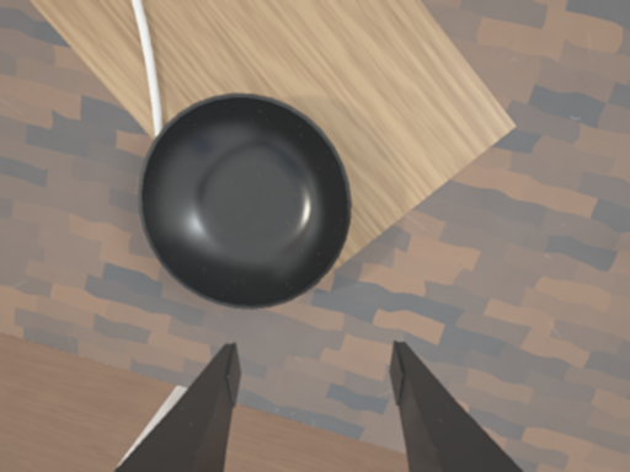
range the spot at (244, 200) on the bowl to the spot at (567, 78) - 28.5 cm
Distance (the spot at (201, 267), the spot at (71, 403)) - 124.9 cm
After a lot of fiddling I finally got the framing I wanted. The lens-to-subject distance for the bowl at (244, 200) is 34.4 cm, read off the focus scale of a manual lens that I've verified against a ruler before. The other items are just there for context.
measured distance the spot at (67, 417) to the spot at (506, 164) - 149.7 cm
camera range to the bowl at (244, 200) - 34.4 cm
